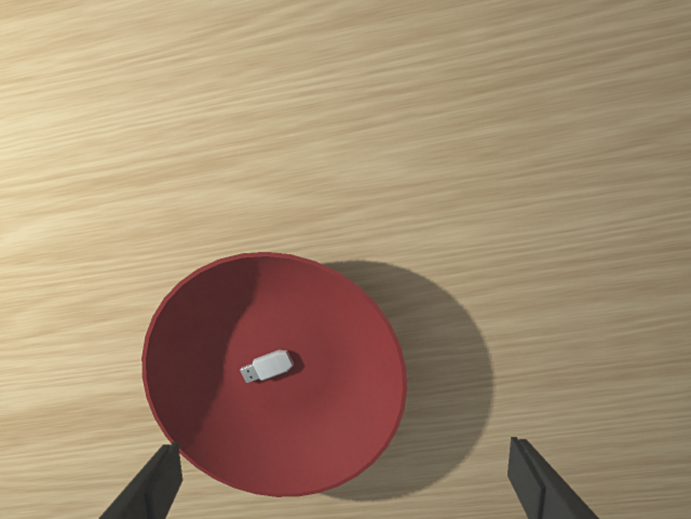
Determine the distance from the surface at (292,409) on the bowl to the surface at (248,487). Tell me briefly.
I'd say 62 mm.
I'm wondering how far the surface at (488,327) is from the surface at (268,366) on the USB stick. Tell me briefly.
Just about 165 mm.
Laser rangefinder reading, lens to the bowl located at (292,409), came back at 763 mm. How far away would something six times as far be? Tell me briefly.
It works out to 4578 mm.
